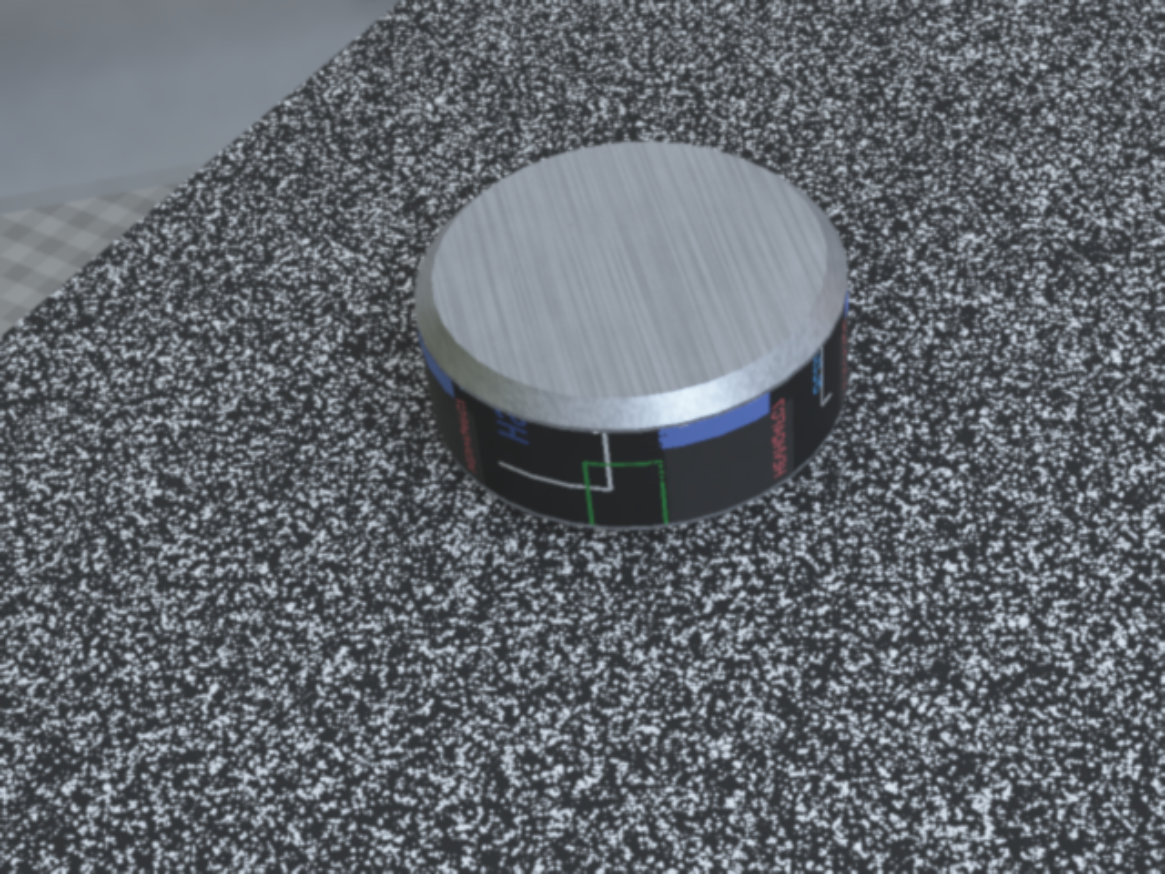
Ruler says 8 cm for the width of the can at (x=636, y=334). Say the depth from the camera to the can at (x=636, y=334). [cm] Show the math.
Real span ≈ 8.0 cm, as given
Edges: (419, 335), (847, 335)
Apparent span = 847 - 419 = 428 px
Focal length ≈ 2170 px
Depth = focal length * real span / apparent span = 2170 * 8.0 / 428 = 40.6 cm
